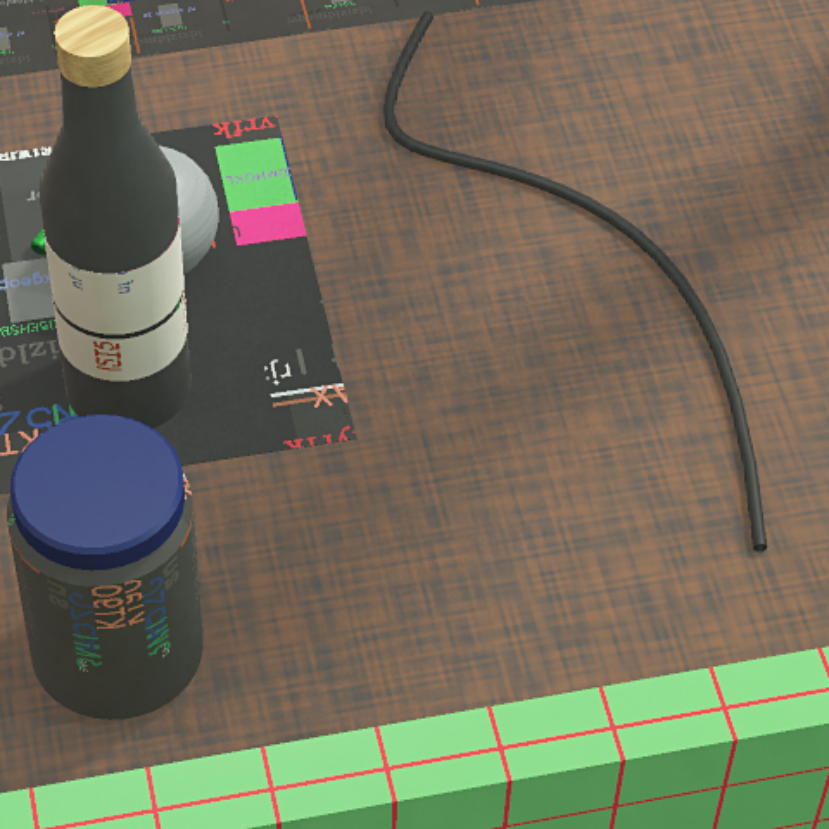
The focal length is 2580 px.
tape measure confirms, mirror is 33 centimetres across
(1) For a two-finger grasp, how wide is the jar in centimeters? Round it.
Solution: 7 centimetres, roughly.
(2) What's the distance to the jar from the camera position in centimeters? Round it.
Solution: It's roughly 102 centimetres from the lens.
